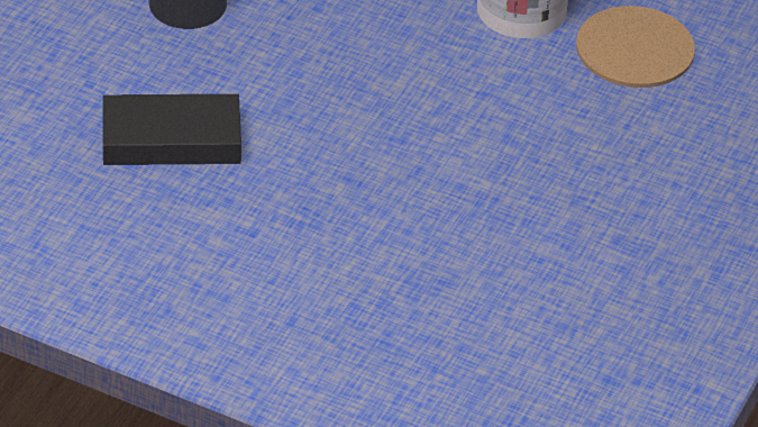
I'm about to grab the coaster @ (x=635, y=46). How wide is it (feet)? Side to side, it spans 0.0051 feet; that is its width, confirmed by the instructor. 0.0051 feet can't be right. It looks like about 0.3 feet.
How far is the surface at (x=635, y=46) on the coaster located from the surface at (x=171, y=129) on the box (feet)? 1.2 feet
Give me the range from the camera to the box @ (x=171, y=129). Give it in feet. 8.5 feet
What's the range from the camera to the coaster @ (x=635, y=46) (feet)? 8.9 feet
